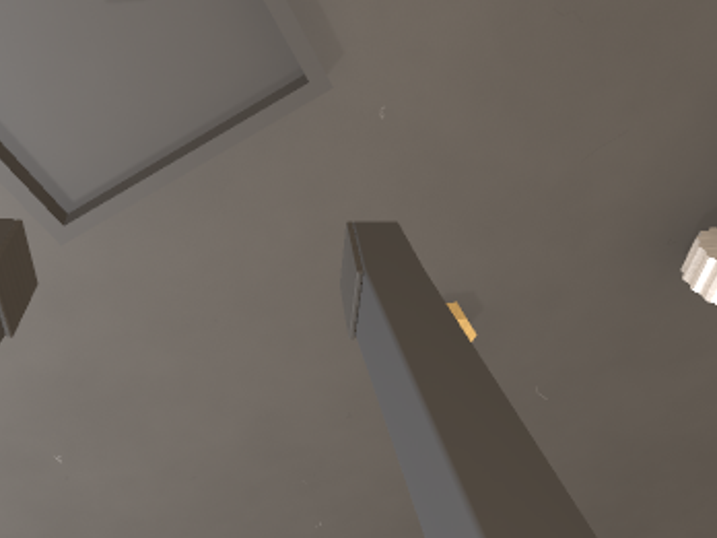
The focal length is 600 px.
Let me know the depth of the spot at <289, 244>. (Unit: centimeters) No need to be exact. About 22 cm
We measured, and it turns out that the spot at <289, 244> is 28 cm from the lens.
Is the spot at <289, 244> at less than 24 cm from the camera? No
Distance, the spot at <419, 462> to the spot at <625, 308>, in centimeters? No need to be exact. About 28 cm
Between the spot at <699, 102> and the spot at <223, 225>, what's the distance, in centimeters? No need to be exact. About 22 cm
